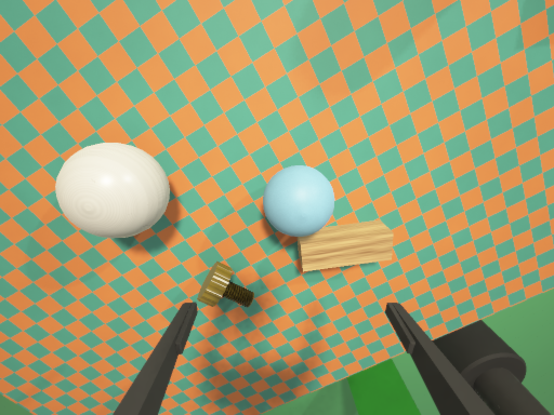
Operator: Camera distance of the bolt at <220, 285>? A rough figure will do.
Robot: The camera is 22 centimeters from the bolt at <220, 285>.
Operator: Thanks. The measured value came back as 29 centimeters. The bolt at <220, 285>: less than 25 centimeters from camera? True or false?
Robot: false
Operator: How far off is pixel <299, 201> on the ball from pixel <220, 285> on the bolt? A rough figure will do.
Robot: It comes to 14 centimeters.
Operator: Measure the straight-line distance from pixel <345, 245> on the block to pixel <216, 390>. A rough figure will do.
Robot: I get 35 centimeters.
